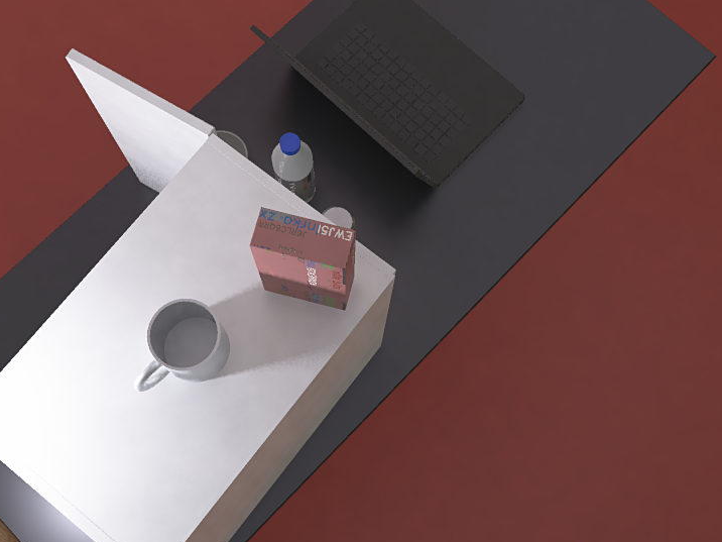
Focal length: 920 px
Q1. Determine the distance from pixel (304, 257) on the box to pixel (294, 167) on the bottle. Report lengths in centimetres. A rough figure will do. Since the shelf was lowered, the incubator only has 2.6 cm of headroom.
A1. ~52 cm

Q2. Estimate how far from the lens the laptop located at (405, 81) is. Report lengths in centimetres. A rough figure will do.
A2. Roughly 155 cm.

